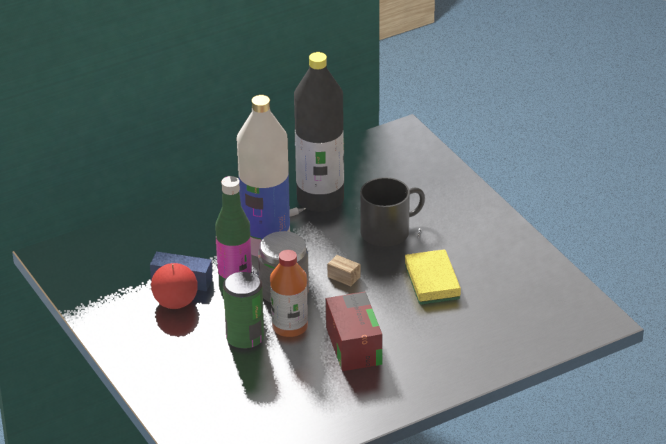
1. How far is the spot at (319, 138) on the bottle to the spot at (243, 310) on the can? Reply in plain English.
Close to 42 centimeters.
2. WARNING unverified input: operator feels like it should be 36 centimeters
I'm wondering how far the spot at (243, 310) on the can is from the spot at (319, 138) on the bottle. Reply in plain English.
They're about 42 centimeters apart.
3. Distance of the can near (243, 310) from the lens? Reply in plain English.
Roughly 373 centimeters.
